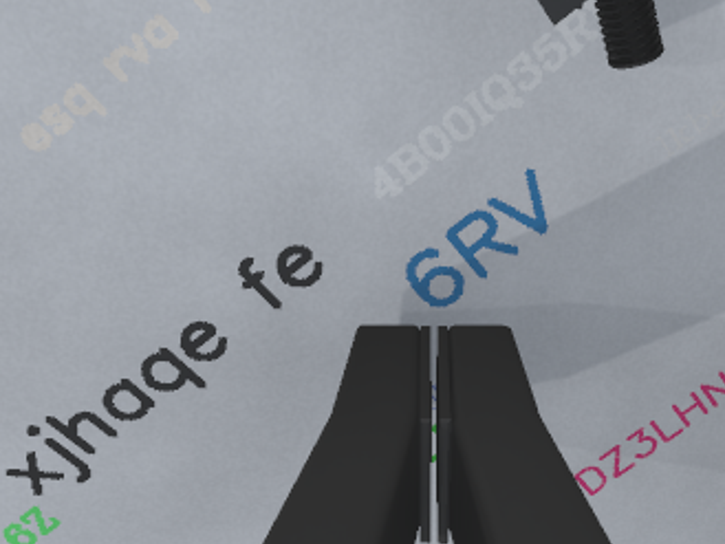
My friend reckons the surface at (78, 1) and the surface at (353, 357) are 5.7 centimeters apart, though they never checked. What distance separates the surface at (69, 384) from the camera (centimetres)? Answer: About 13.3 centimeters.
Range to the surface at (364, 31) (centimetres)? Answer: About 11.5 centimeters.
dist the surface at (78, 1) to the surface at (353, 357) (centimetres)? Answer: About 6.1 centimeters.
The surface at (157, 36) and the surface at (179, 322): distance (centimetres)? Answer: About 4.3 centimeters.
